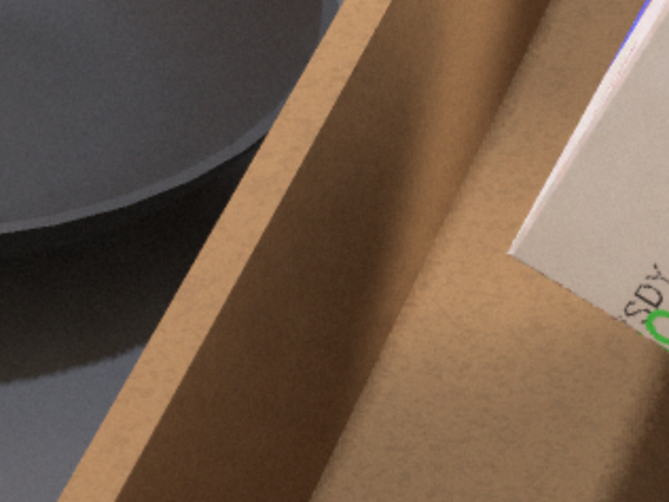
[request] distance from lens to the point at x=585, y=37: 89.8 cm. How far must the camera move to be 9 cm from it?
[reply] It works out to 80.8 cm.
